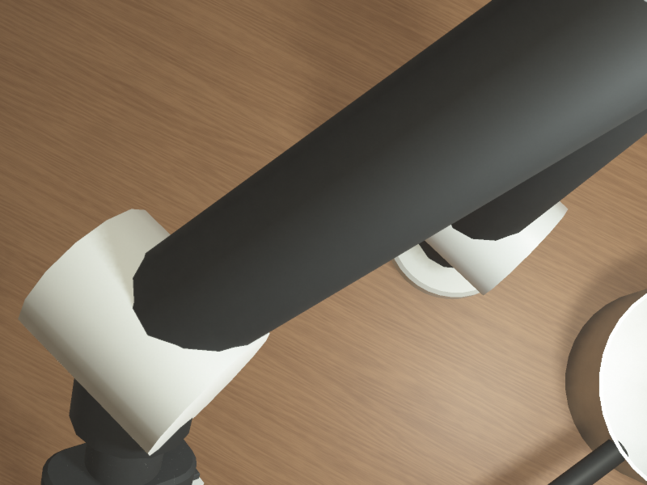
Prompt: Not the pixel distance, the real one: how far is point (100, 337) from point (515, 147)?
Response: 25cm.

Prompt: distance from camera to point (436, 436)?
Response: 82.7cm.

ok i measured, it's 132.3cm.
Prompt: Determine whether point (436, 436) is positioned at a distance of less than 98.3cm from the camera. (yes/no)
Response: No.

